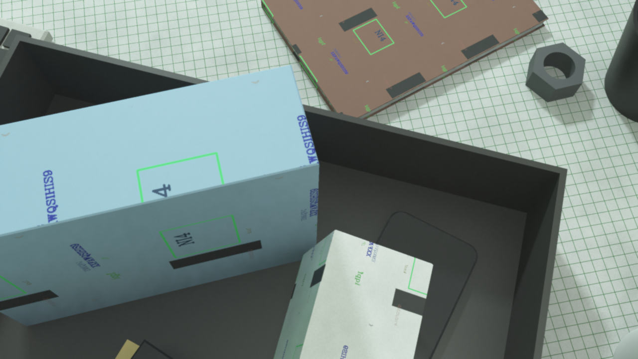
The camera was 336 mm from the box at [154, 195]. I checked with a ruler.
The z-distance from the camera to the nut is 550 mm.
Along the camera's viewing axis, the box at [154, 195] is 336 mm out.
